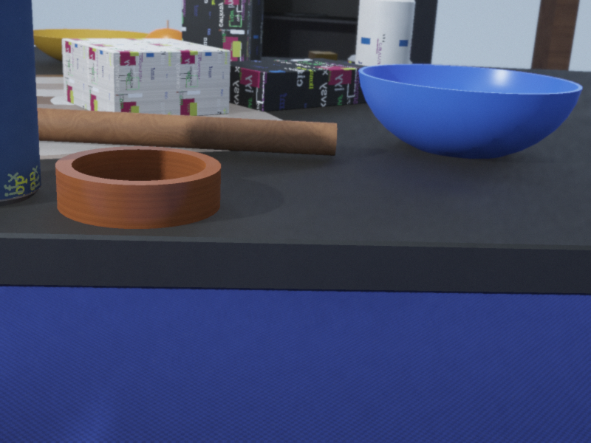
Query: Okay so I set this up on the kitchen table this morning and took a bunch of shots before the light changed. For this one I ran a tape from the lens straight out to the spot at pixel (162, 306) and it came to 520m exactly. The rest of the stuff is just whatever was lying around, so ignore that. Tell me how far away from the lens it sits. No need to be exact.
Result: I think there's been a mix-up: it looks like 2.09m, not 520m.
